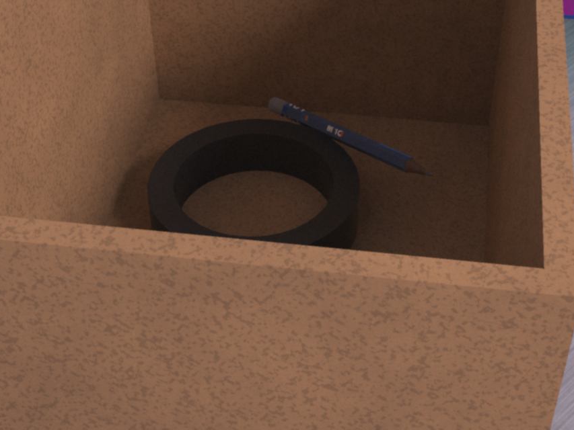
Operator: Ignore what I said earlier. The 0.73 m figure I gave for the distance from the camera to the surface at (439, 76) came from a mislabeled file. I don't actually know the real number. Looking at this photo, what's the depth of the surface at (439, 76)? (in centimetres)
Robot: 56.8
